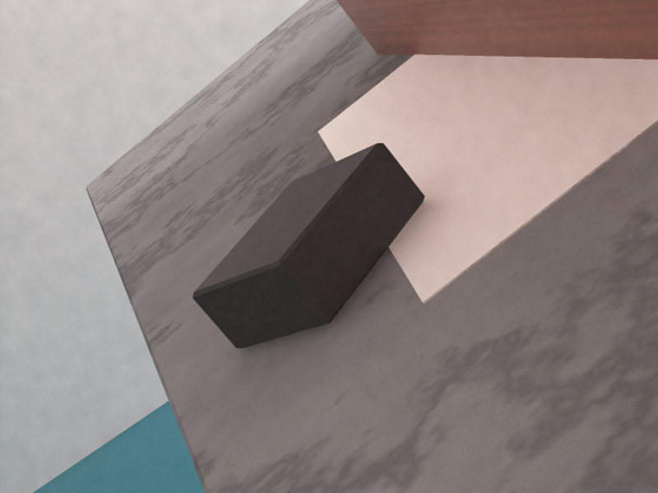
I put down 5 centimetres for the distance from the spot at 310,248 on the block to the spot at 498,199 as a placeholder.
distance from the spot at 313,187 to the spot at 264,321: 4.8 centimetres.
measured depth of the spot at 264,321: 37.7 centimetres.
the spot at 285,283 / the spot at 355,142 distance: 17.5 centimetres.
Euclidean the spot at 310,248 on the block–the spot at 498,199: 5.6 centimetres.
